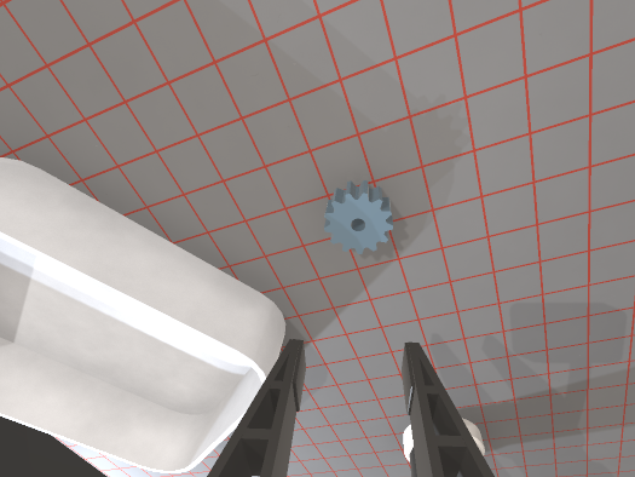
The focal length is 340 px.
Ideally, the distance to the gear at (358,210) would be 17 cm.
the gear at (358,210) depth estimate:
22.6 cm.
